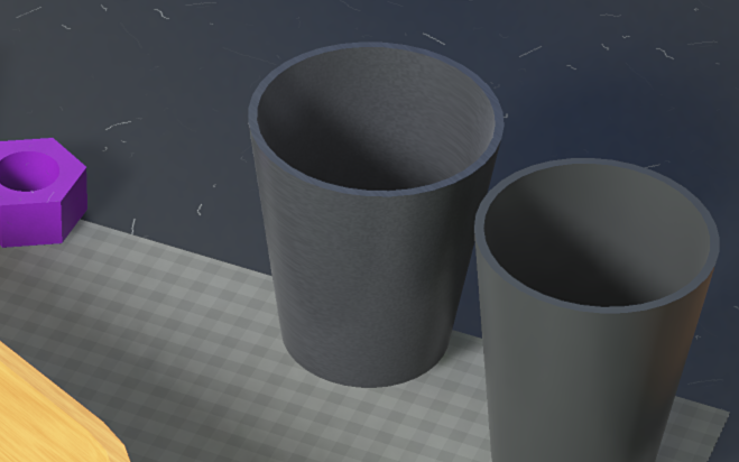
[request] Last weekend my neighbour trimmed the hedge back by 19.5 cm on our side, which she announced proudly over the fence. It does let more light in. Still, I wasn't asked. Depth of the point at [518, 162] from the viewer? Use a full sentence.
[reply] Relative to the camera, the point at [518, 162] sits at a depth of 113.2 cm.
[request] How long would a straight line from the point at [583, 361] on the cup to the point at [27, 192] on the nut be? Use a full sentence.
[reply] The segment joining the point at [583, 361] on the cup and the point at [27, 192] on the nut has a length of 24.9 cm.
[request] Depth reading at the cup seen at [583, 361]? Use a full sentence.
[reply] The range from the camera to the cup seen at [583, 361] is 92.6 cm.
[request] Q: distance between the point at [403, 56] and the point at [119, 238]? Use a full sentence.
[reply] The direct distance between the point at [403, 56] and the point at [119, 238] works out to 13.9 cm.
